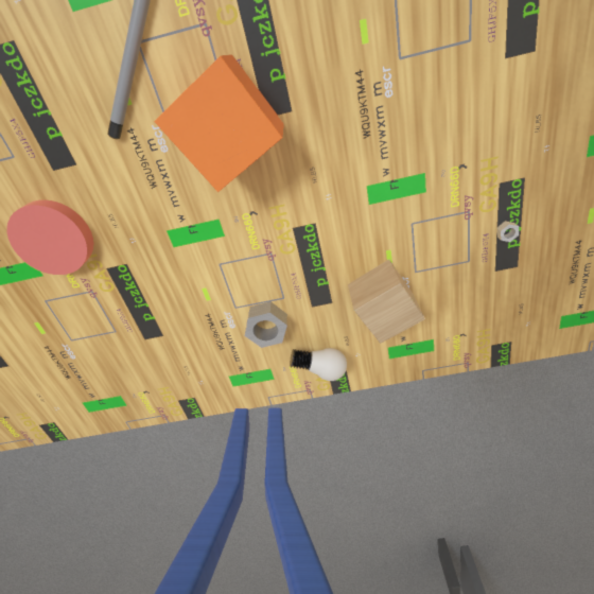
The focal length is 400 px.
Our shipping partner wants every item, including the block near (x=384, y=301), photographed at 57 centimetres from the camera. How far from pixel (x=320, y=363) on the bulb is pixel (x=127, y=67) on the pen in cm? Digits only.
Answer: 25
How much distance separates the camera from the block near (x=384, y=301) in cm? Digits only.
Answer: 28.7
